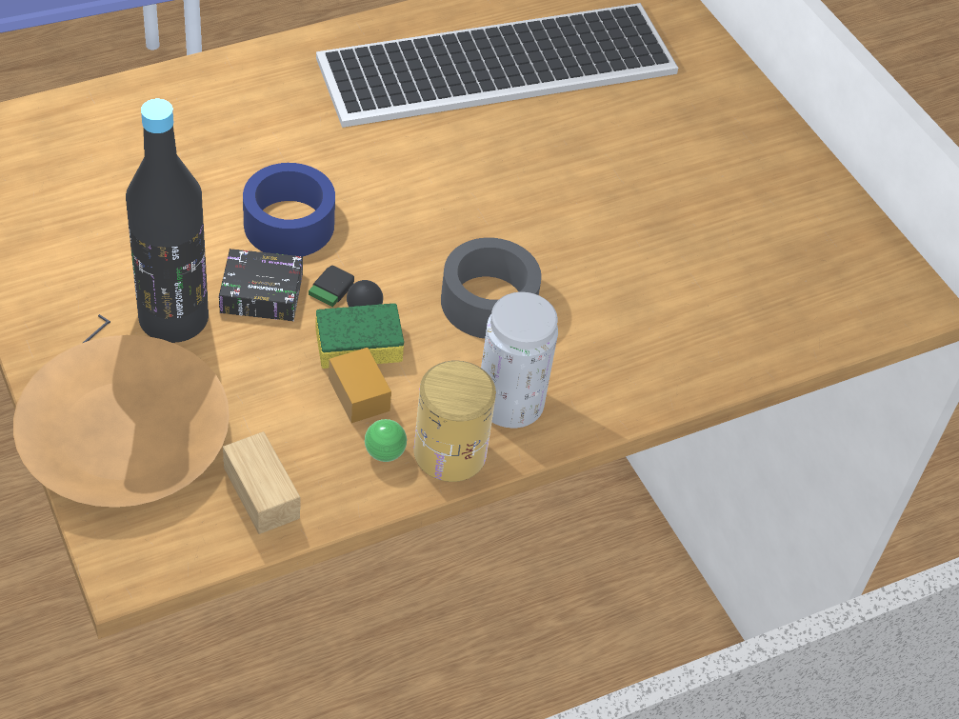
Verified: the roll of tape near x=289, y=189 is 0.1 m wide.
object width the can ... 0.07 m
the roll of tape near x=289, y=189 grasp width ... 0.1 m
